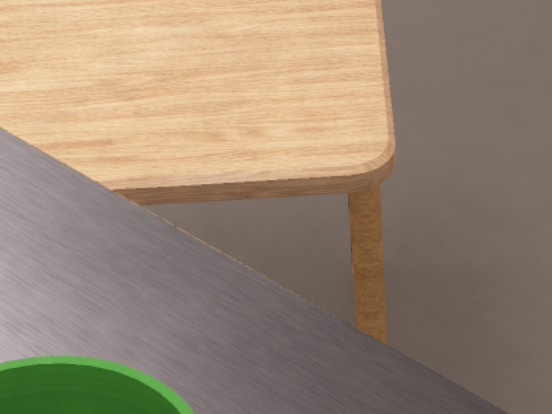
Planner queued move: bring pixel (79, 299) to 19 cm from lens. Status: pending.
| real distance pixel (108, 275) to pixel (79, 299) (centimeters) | 1.6 |
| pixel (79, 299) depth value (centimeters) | 61.9 |
